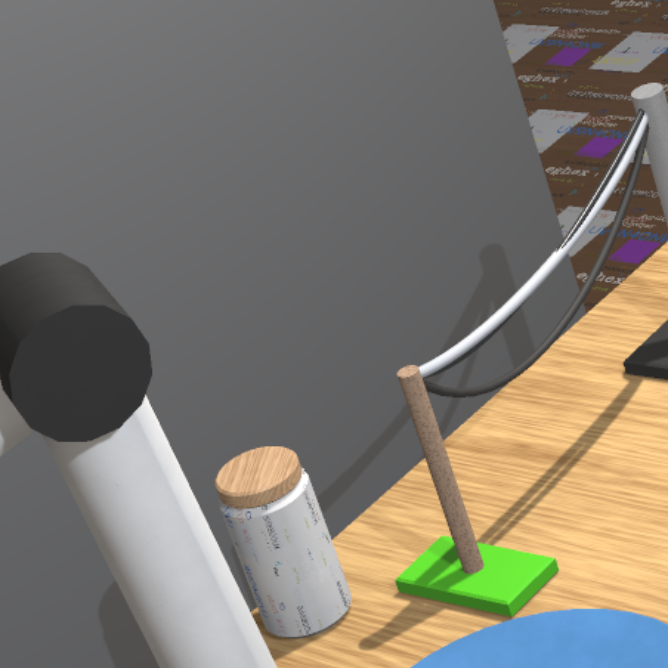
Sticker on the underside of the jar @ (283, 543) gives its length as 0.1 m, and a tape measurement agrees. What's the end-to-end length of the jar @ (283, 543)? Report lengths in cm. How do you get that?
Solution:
Physical size ≈ 10.0 cm, as given
Answer: 10.0 cm
